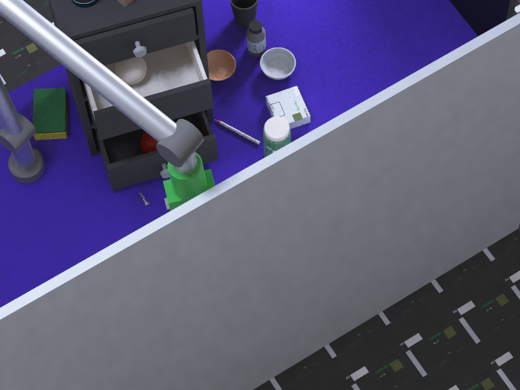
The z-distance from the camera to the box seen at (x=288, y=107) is 3.61 m.
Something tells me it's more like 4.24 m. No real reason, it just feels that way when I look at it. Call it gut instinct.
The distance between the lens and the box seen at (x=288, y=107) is 3.61 m.
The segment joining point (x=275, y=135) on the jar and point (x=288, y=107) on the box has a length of 0.17 m.
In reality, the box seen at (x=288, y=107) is 0.08 m wide.
